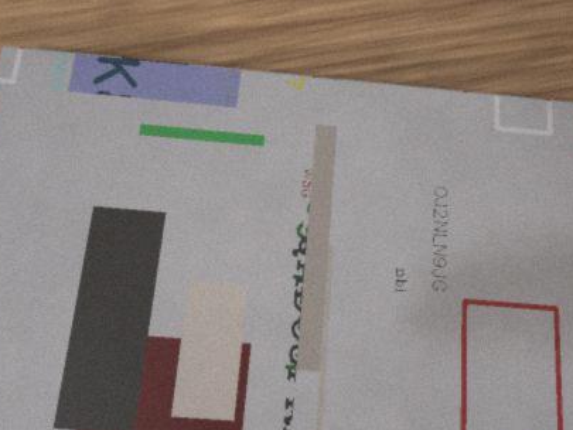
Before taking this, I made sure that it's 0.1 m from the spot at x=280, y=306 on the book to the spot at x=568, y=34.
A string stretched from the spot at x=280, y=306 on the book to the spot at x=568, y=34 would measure 0.1 m.
